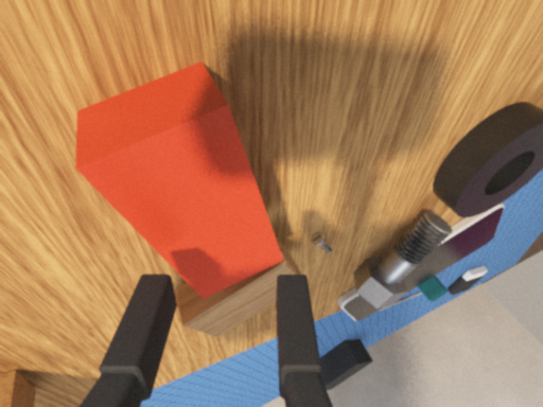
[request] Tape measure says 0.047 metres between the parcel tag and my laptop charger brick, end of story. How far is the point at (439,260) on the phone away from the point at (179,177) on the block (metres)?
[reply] Around 0.267 metres
